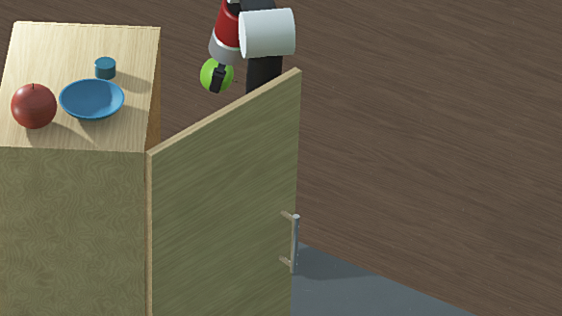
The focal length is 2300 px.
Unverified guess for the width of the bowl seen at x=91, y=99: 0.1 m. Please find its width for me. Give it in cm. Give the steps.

Depth ≈ 335.6 cm
Edges: (59, 99), (123, 99)
Span in the image = 123 − 59 = 64 px
Physical span = depth × span in the image / focal length = 335.6 × 64 / 2300 = 9.3 cm
